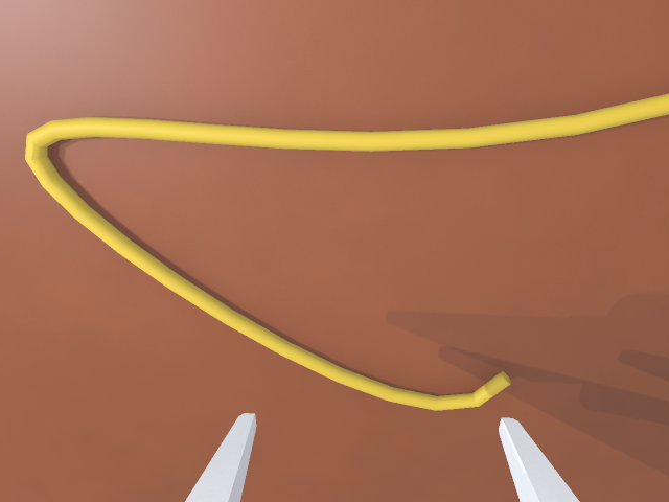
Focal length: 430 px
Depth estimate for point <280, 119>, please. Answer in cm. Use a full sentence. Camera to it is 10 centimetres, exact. The camera is separated from point <280, 119> by 10 centimetres.
